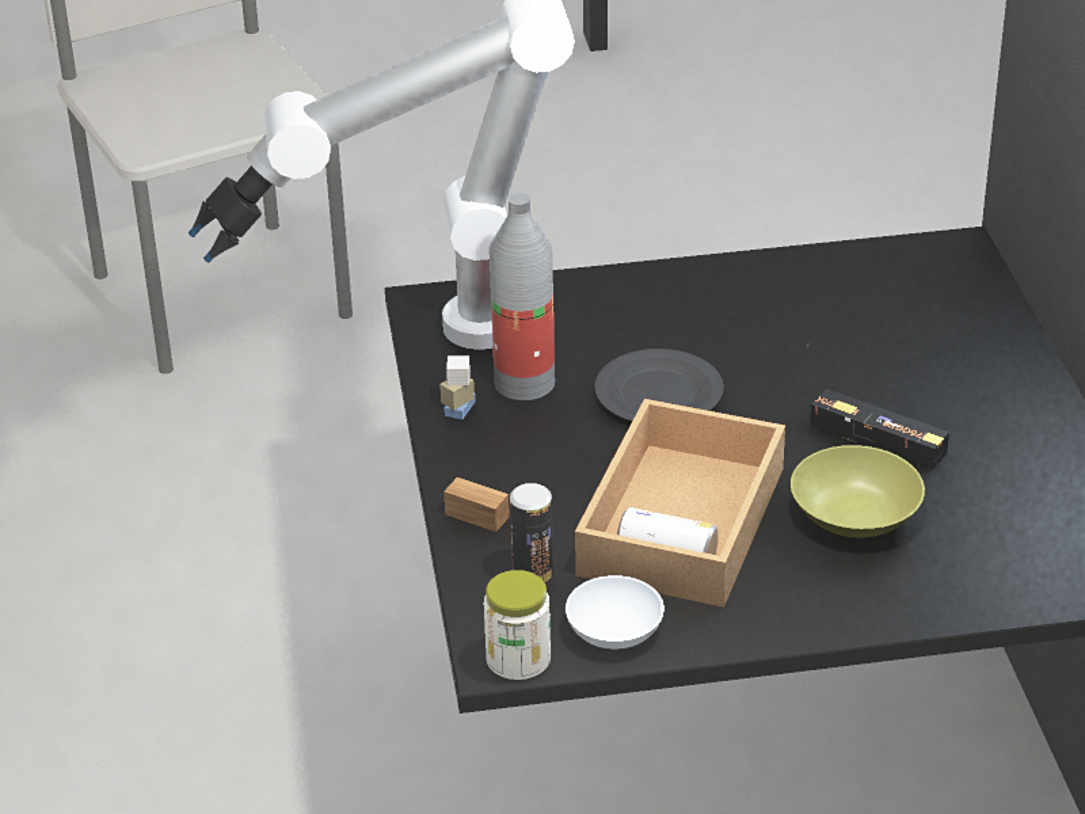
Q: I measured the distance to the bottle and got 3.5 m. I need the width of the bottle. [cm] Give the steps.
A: Depth = 350.0 cm, as given
Opposite edges: (492, 297), (553, 295)
Apparent size = sqrt((553 - 492)**2 + (297 - 295)**2) = 61 px
Focal length ~ 2330 px
Real size = depth * apparent size / focal length = 350.0 * 61 / 2330 = 9.2 cm
